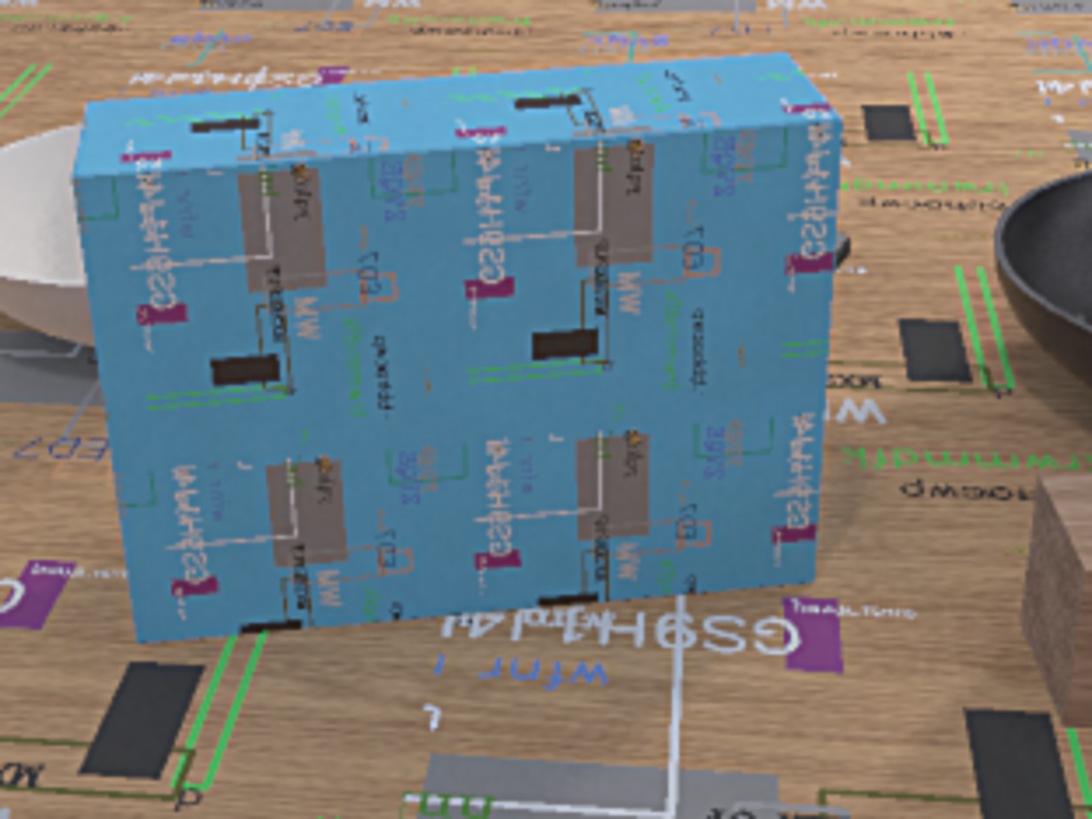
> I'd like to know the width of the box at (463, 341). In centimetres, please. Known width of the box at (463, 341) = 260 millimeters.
26
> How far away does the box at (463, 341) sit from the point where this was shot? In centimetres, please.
65.6
